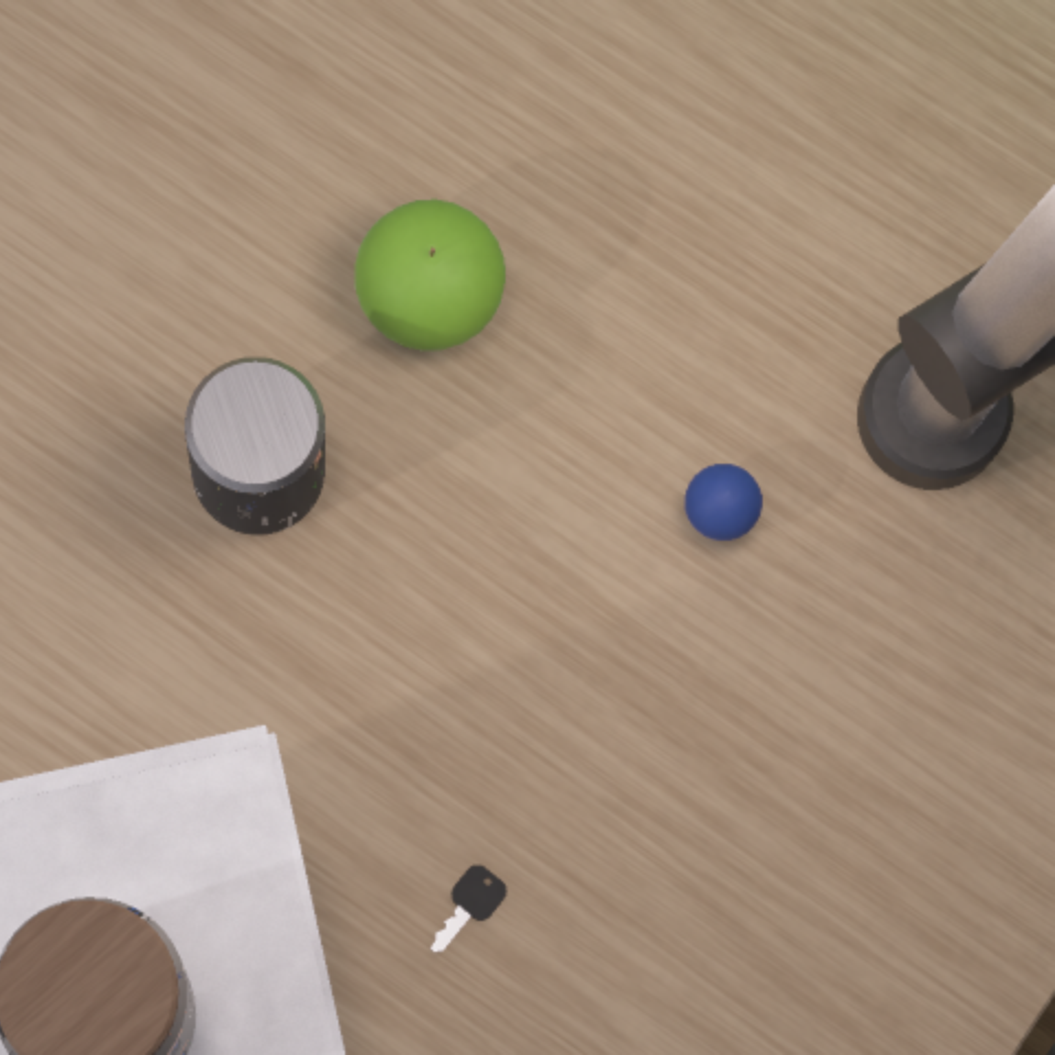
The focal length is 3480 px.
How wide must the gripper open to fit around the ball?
0.04 m.
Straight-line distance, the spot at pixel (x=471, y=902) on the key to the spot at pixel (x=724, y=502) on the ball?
0.26 m.
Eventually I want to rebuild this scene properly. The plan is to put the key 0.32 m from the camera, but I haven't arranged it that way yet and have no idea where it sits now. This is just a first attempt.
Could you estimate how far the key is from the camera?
1.88 m.
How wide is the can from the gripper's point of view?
0.07 m.
